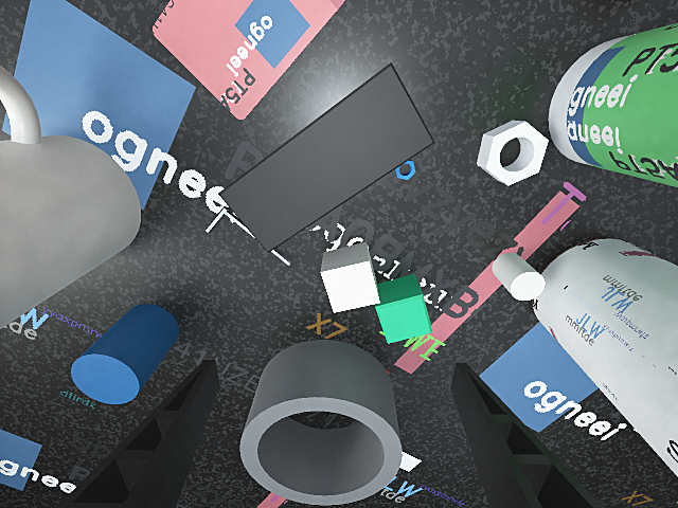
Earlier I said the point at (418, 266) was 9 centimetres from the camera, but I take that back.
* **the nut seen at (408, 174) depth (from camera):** 17 centimetres
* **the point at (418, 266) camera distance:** 20 centimetres
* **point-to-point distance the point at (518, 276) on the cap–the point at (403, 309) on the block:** 6 centimetres
